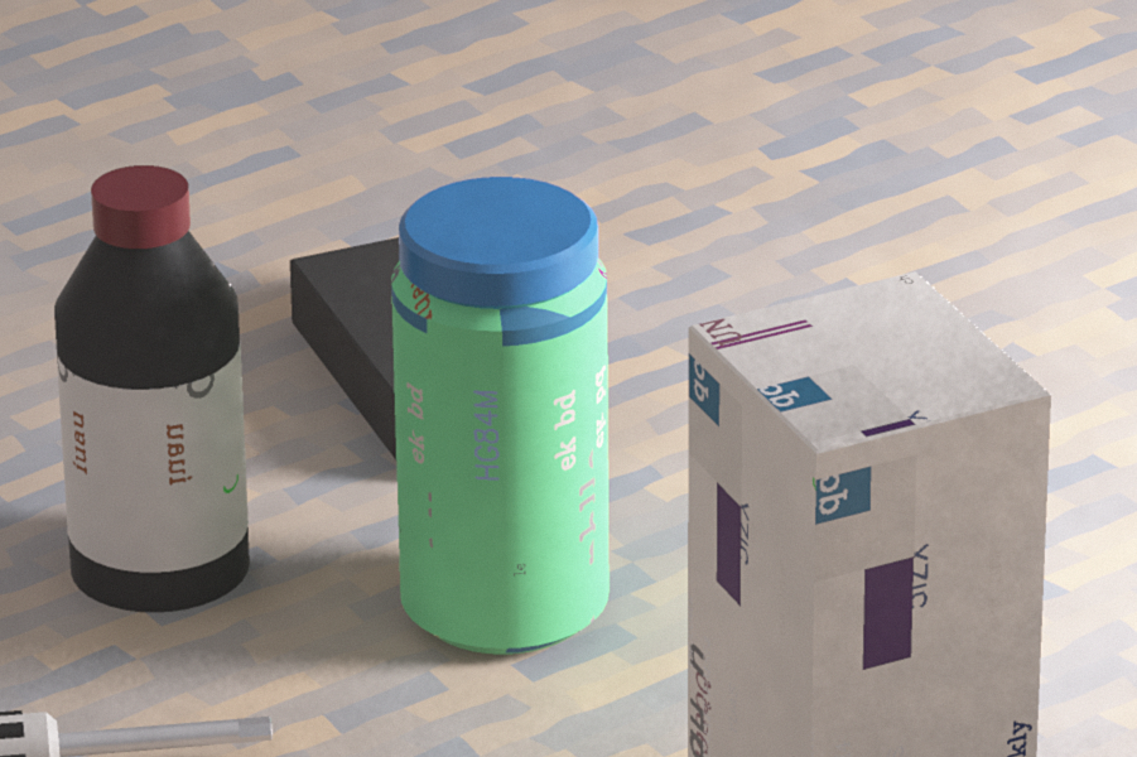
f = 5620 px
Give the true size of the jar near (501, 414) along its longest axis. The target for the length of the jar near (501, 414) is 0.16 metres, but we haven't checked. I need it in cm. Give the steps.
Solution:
Depth: about 171.6 cm
Endpoints: (498, 177), (502, 654)
Apparent size = sqrt((502 - 498)^2 + (654 - 177)^2) = 477 px
Actual size = depth * apparent size / focal length = 171.6 * 477 / 5620 = 14.6 cm
